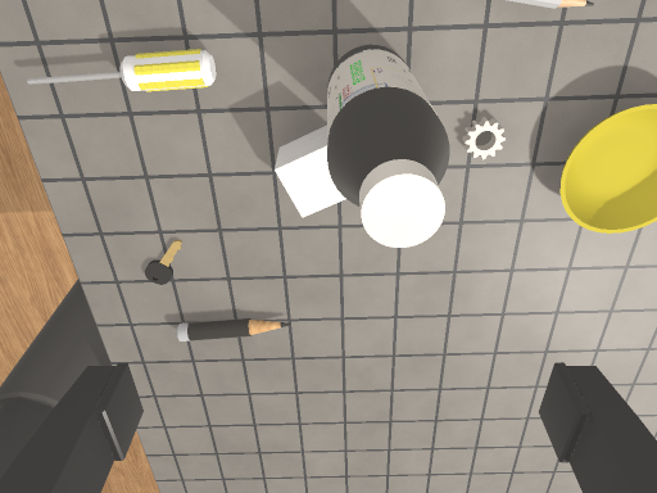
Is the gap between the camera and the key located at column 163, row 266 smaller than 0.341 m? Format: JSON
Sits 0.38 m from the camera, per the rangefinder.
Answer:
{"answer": false}
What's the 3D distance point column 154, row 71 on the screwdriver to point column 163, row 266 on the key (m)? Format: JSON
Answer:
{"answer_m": 0.153}
